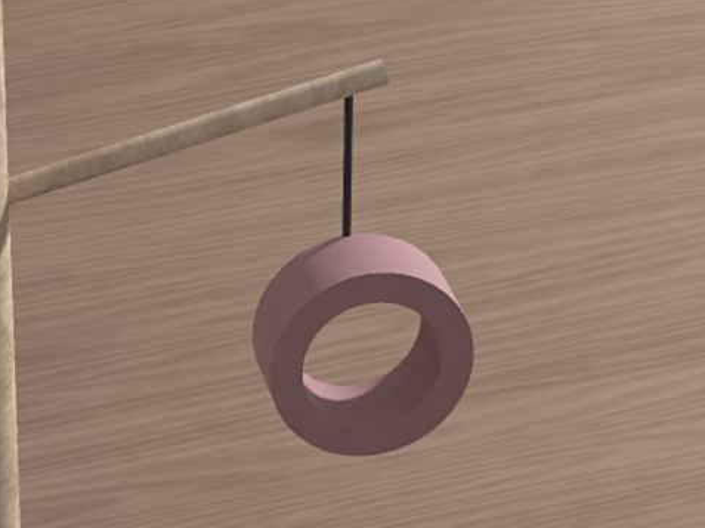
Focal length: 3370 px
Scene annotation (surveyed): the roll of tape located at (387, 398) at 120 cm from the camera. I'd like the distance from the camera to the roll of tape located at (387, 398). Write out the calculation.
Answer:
Distance from the camera = 120.0 cm (as stated)
So the depth is 120.0 cm.
